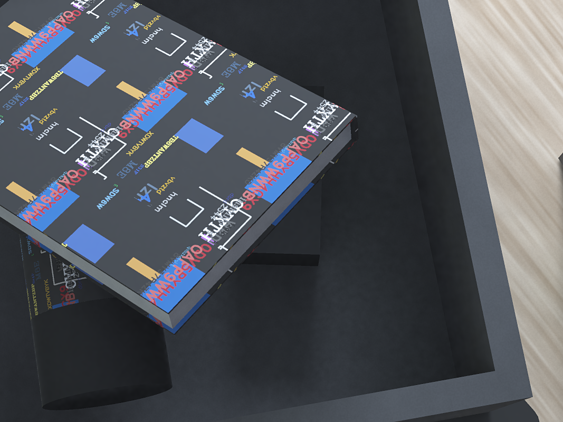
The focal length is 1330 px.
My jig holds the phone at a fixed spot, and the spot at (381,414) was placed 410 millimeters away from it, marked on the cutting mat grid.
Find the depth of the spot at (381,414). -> You said it's 410 millimeters.
